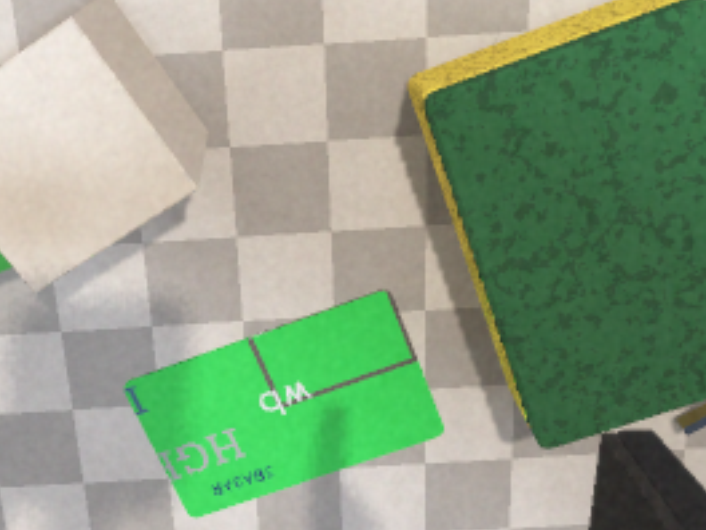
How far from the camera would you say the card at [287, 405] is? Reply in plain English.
The card at [287, 405] is at a depth of 25.3 centimetres.
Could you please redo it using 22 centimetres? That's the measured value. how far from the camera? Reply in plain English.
The distance between the lens and the card at [287, 405] is 22 centimetres.
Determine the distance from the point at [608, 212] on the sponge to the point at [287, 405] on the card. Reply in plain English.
The distance from the point at [608, 212] on the sponge to the point at [287, 405] on the card is 9.6 centimetres.
